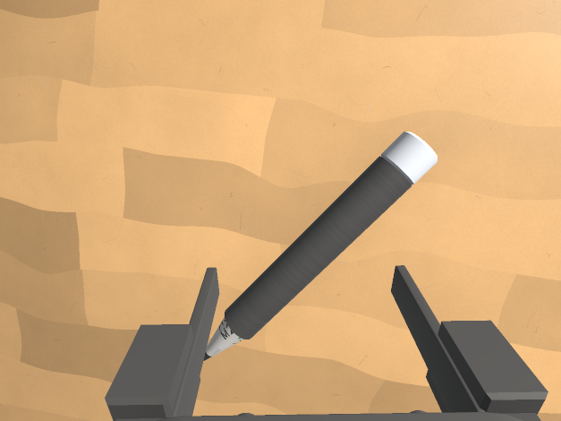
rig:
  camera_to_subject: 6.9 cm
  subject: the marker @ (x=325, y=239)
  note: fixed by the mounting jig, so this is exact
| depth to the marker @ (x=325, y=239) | 6.9 cm |
